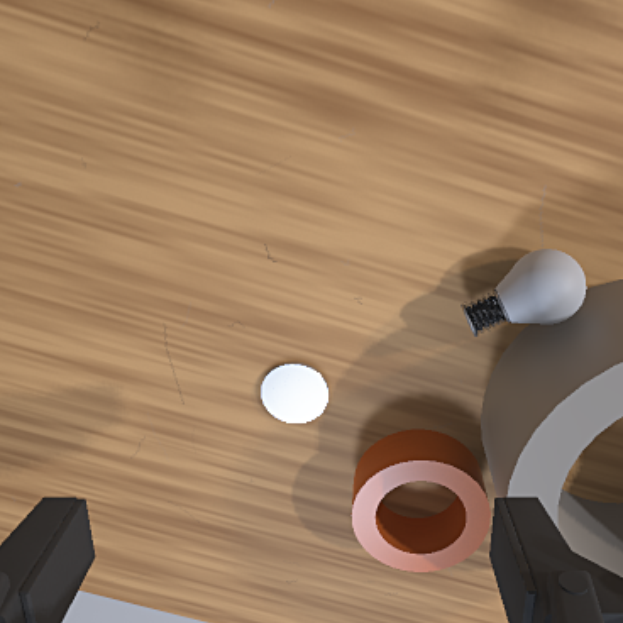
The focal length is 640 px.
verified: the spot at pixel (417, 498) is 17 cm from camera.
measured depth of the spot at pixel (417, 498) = 17 cm
